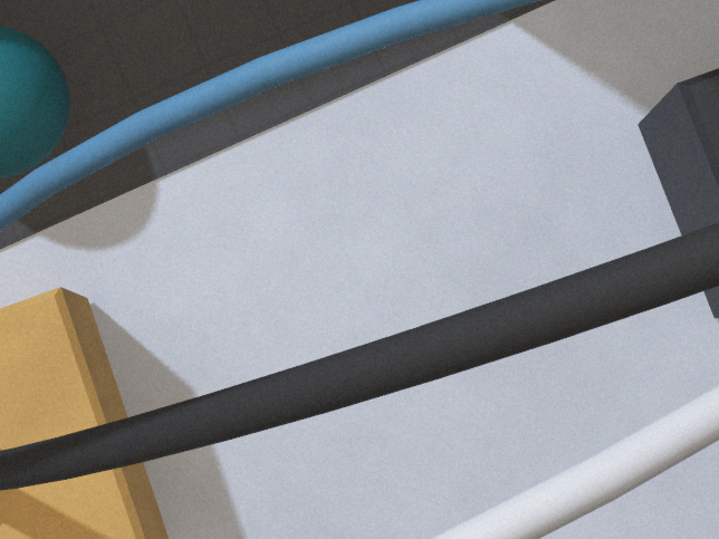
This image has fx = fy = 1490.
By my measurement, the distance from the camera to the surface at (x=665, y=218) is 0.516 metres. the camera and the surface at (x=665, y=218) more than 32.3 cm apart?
Yes.

